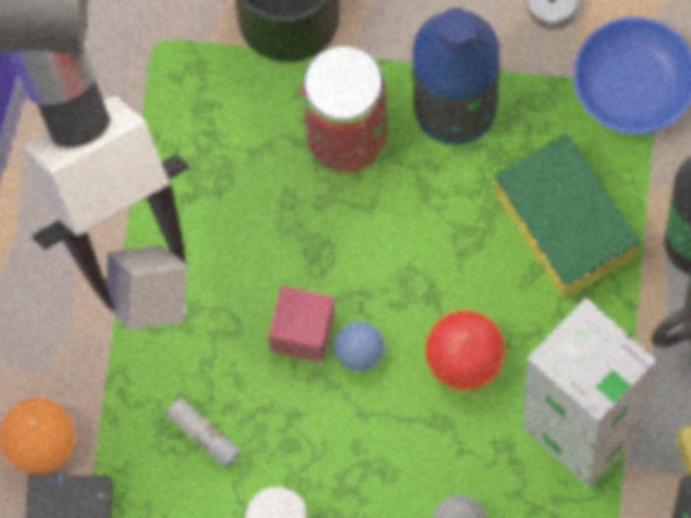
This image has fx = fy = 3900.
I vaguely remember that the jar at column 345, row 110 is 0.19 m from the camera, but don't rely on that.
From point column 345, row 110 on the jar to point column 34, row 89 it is 0.33 m.
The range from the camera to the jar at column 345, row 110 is 3.06 m.
